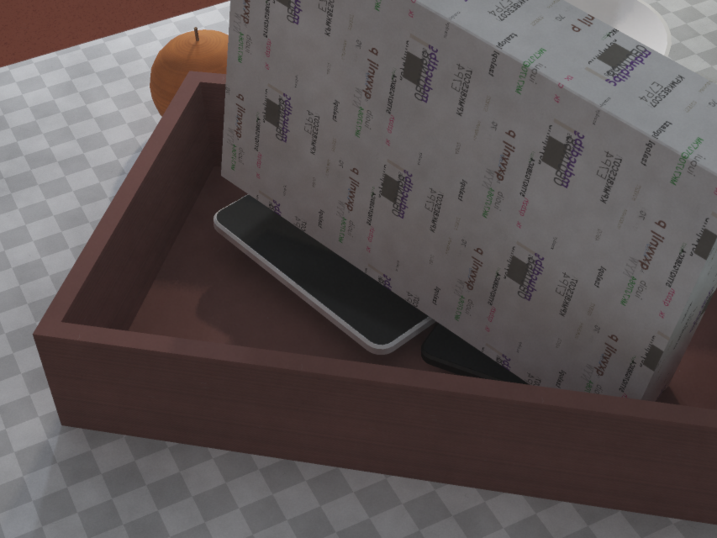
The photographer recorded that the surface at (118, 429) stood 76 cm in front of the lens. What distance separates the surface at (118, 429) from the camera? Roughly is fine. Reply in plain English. The depth is 76 cm.
